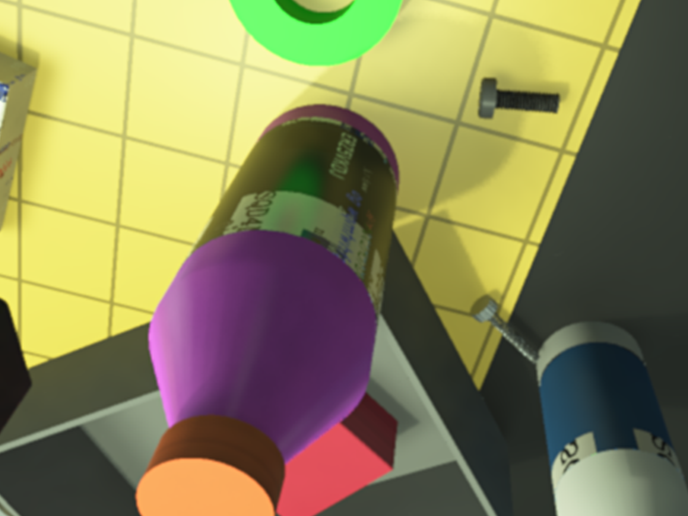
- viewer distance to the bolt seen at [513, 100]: 27.3 centimeters
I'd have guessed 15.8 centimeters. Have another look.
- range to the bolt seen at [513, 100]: 27.3 centimeters
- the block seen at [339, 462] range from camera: 34.5 centimeters
